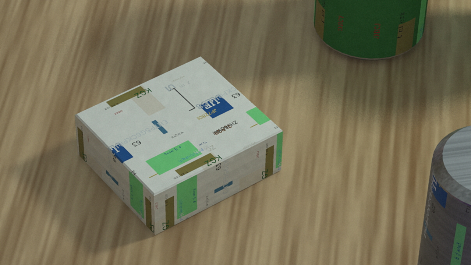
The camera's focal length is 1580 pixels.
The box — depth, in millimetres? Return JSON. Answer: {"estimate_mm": 825}
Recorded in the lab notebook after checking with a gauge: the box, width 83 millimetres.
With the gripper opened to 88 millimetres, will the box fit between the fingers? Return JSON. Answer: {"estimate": true}
